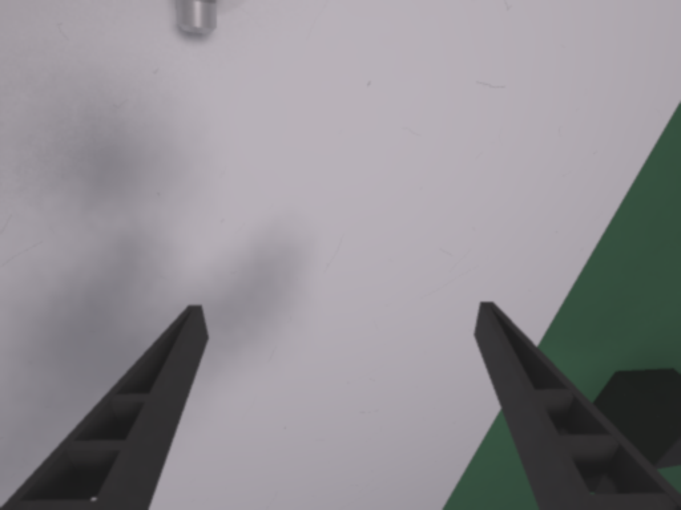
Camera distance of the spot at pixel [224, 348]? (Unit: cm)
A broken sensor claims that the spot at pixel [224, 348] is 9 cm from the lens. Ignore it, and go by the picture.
29.1 cm
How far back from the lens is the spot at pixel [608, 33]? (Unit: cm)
24.5 cm
